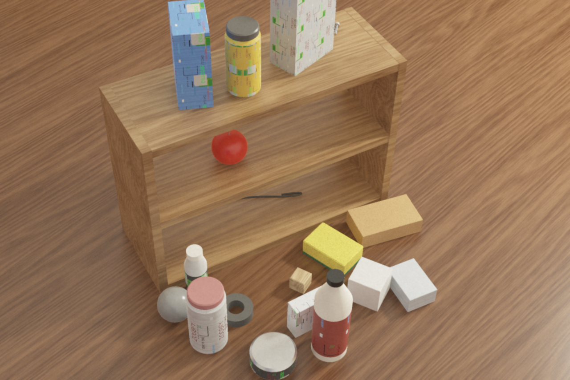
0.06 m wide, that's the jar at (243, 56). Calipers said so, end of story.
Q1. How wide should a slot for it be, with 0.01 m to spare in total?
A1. It works out to 0.07 m.

